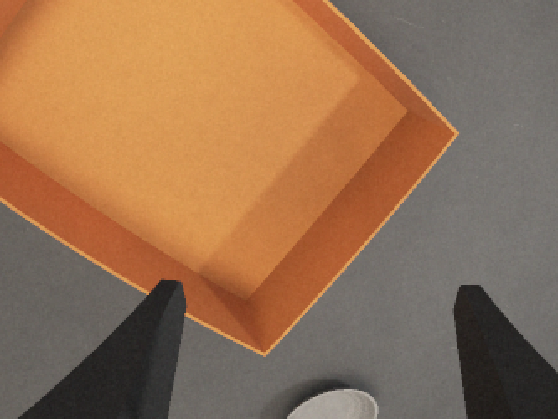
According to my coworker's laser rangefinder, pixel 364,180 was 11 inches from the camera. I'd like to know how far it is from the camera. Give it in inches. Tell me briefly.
11 inches, going by the figure you gave.
